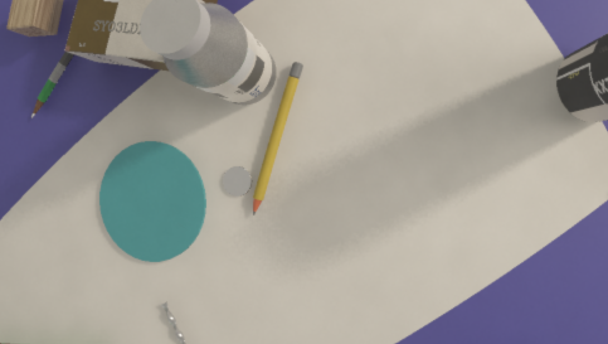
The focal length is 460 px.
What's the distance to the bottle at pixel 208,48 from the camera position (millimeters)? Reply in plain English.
About 210 mm.
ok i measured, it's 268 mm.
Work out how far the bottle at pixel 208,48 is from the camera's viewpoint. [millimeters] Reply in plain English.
No need to estimate: it's 268 mm.
